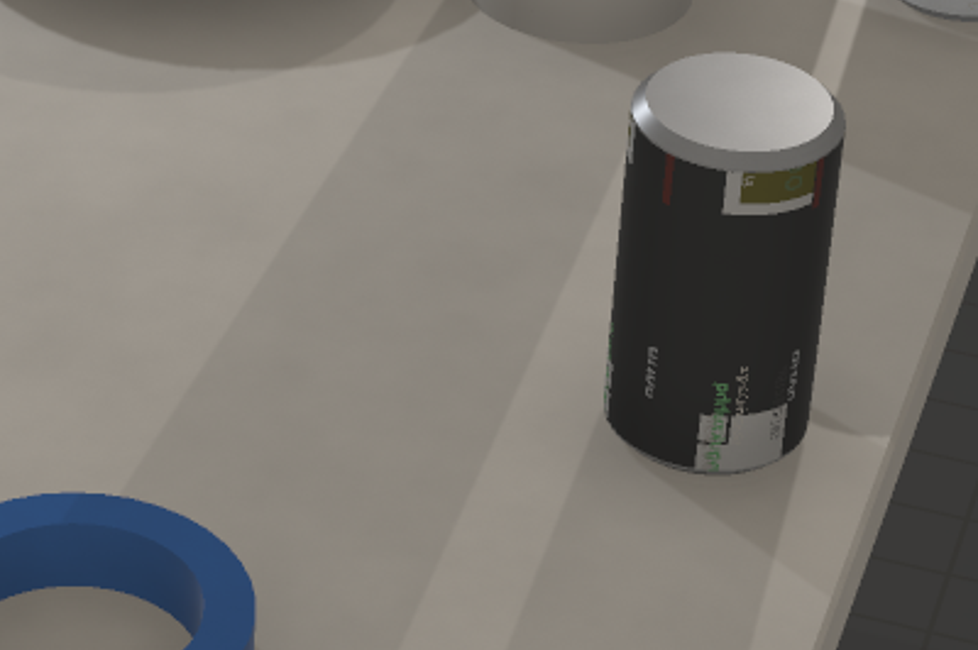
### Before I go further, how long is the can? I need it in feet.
Somewhere around 0.4 ft.

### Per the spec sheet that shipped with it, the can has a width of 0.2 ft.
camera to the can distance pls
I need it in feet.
That's 3.9 ft.

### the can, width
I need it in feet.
0.2 ft wide.

